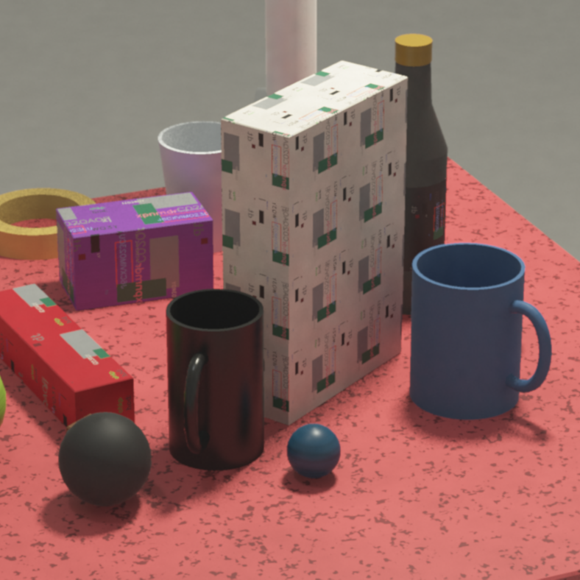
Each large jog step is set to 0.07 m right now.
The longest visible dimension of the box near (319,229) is 0.26 m.
